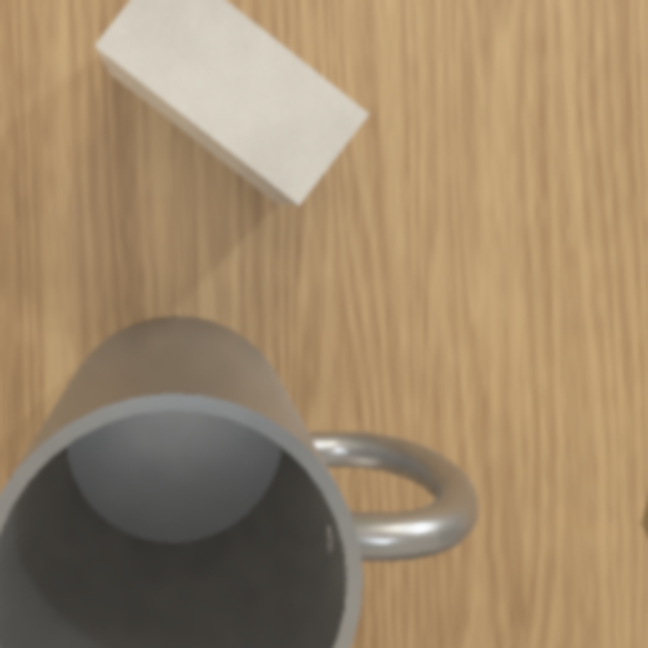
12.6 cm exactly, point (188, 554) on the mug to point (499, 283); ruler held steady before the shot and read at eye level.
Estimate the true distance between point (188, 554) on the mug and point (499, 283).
12.6 cm

